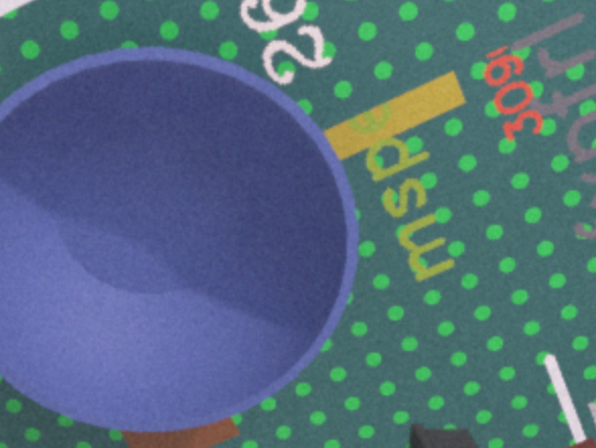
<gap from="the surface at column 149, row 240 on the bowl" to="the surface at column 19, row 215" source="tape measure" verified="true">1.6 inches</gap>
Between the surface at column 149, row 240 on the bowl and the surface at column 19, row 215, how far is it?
1.6 inches.
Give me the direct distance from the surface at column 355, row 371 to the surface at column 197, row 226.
3.1 inches.
